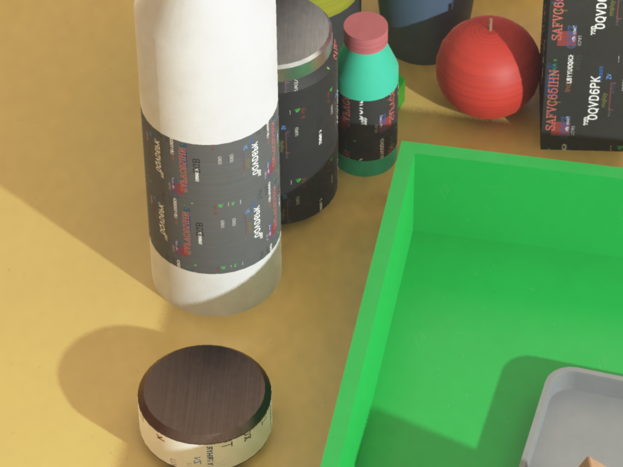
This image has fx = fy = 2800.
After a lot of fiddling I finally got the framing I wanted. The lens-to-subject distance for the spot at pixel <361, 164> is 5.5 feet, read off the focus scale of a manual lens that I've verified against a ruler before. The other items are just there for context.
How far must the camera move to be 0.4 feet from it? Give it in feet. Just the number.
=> 5.1
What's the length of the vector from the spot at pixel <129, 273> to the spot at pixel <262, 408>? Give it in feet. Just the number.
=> 0.5
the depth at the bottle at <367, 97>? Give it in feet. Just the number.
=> 5.4
